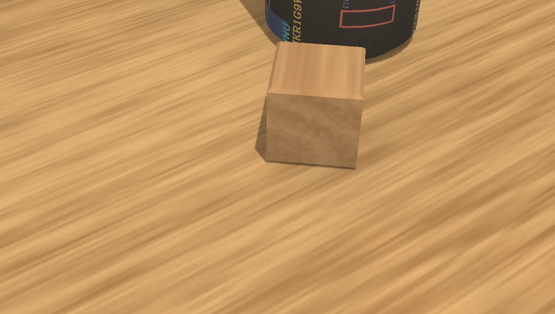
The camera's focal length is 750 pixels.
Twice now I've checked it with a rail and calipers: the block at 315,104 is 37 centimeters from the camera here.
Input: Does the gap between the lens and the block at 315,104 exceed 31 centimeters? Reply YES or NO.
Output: YES.
